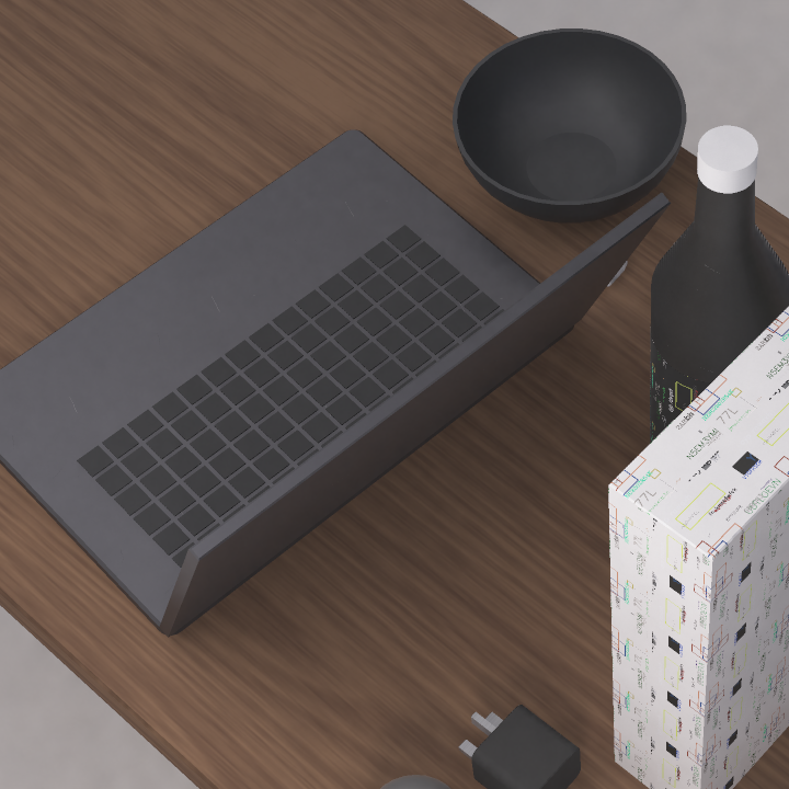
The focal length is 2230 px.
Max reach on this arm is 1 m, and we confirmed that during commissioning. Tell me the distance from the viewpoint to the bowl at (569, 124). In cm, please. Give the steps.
Actual size ~ 15.2 cm
Opposite edges: (453, 126), (685, 126)
Size in the image = 685 - 453 = 232 px
Depth = focal length * actual size / size in the image = 2230 * 15.2 / 232 = 146.1 cm
